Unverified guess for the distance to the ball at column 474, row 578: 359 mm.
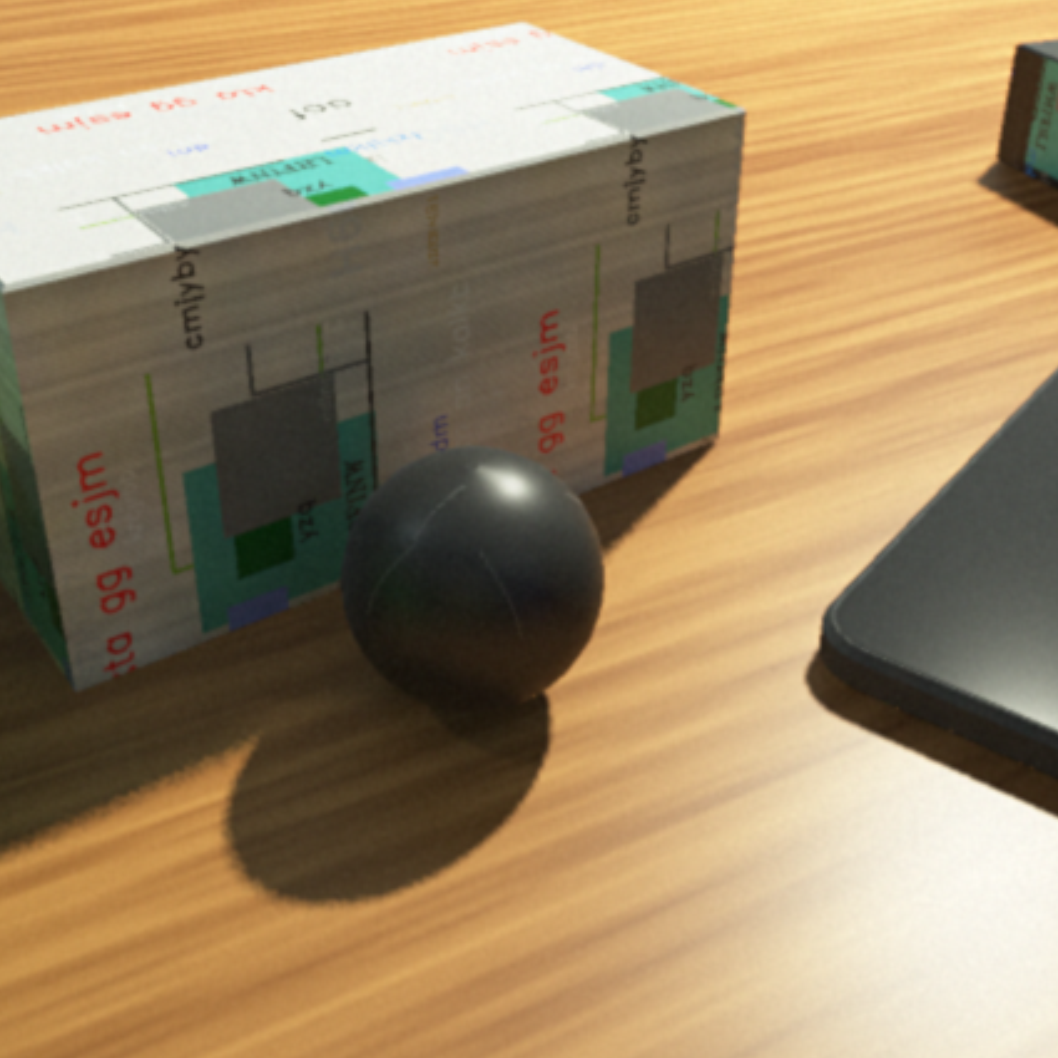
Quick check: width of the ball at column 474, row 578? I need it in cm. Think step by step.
Distance: about 21.3 cm
Endpoints: (342, 578), (603, 578)
Span in pixels = 603 - 342 = 261 px
Focal length: about 1470 px
Actual span = distance * span in pixels / focal length = 21.3 * 261 / 1470 = 3.8 cm
